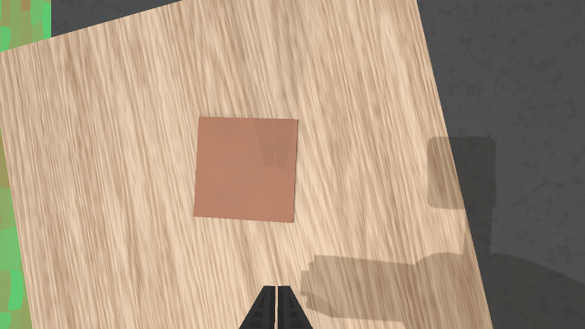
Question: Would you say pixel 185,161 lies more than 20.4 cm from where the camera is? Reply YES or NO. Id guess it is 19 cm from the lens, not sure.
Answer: YES.

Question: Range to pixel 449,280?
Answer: About 22.3 cm.

